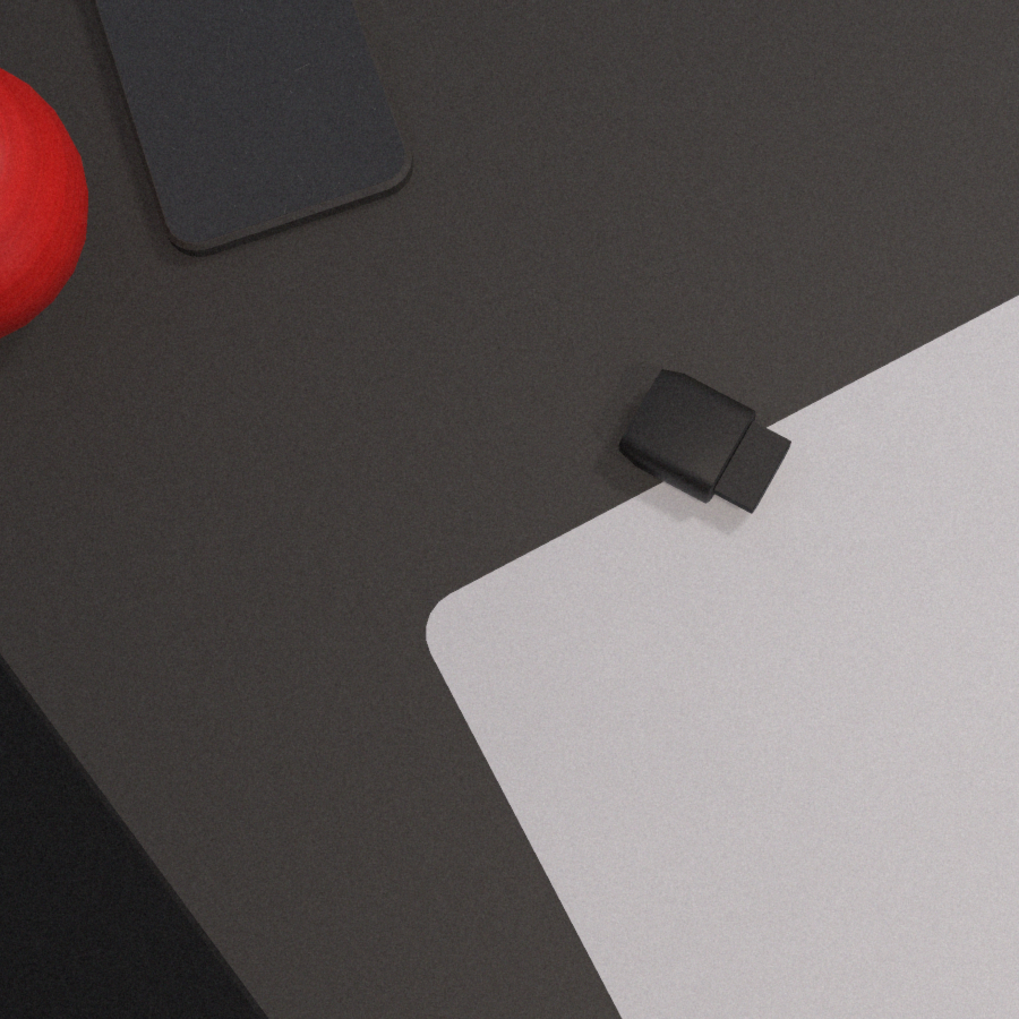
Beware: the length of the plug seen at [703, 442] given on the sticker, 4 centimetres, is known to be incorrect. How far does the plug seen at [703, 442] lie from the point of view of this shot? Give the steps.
Physical span ≈ 4.3 cm
Edges: (638, 408), (771, 479)
Apparent span = √((771 - 638)² + (479 - 408)²) = 151 px
Focal length ≈ 1970 px
Distance from the camera = focal length · physical span / apparent span = 1970 · 4.3 / 151 = 56.1 cm
